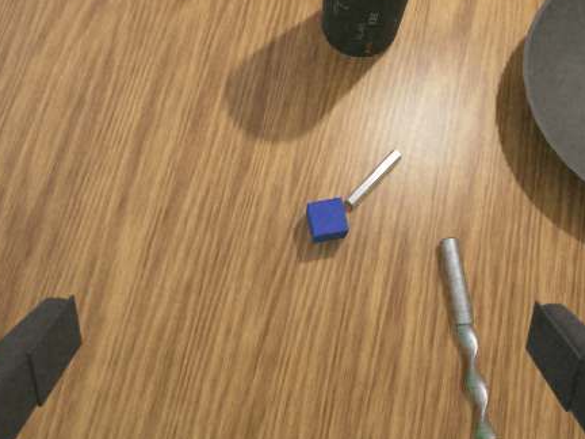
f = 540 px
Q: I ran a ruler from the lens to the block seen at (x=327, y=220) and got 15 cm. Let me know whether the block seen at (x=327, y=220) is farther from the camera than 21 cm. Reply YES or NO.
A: NO.
